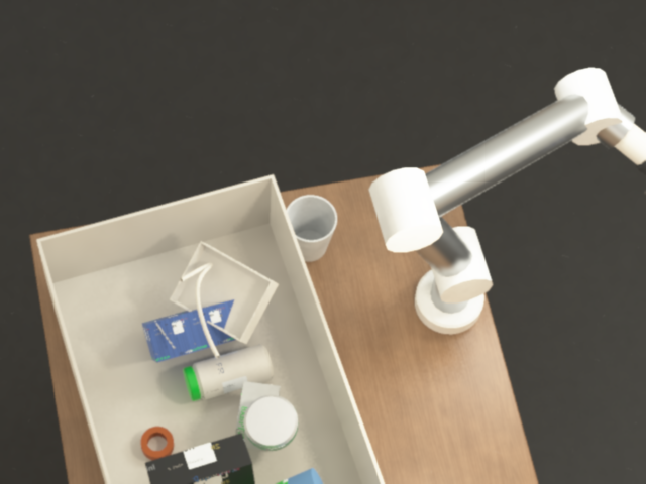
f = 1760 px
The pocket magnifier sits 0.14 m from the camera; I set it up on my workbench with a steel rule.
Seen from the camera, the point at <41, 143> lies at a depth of 3.9 m.
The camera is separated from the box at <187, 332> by 2.8 m.
